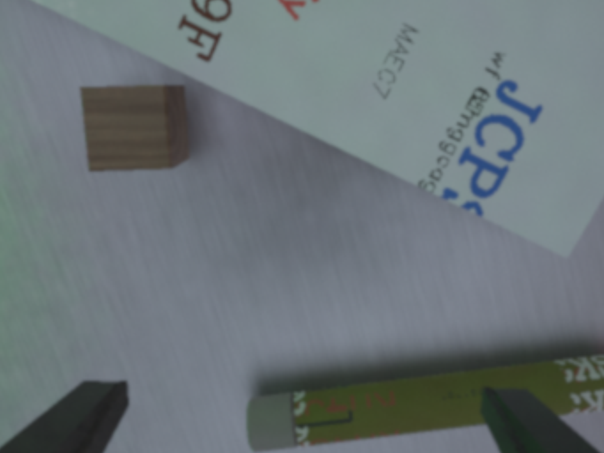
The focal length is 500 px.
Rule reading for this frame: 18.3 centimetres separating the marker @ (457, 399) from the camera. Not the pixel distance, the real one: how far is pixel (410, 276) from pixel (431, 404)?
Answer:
4.4 centimetres
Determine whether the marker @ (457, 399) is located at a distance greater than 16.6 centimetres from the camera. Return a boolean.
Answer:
True
